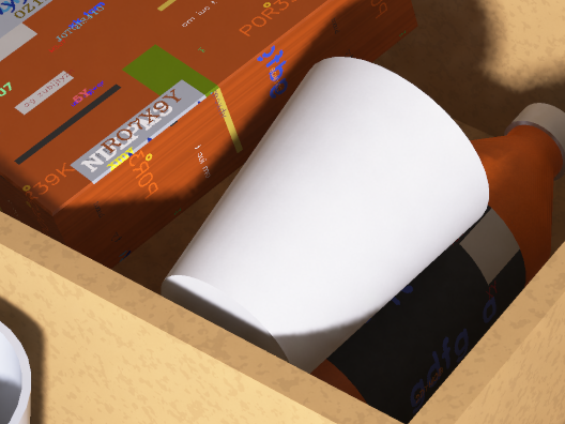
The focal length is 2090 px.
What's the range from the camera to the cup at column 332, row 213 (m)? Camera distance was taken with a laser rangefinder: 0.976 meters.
0.976
